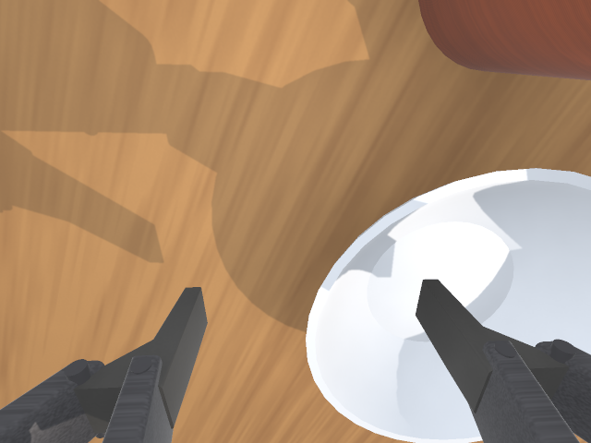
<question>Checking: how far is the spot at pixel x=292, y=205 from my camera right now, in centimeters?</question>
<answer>Roughly 10.8 centimetres</answer>
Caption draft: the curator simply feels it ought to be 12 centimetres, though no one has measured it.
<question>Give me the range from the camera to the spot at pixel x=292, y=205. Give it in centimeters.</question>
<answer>Roughly 10.8 centimetres</answer>
